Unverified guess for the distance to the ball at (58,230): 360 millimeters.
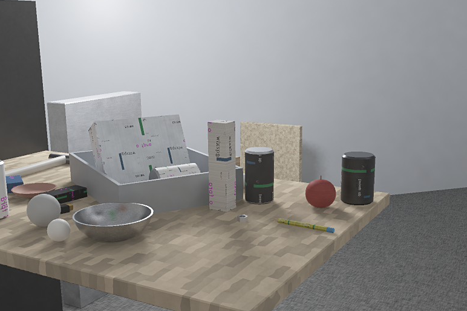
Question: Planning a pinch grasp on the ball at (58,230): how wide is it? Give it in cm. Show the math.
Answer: Depth ≈ 110.7 cm
Edge pixels: (47, 230), (70, 230)
Apparent size = 70 - 47 = 23 px
Focal length ≈ 590 px
True size = depth · apparent size / focal length = 110.7 · 23 / 590 = 4.3 cm
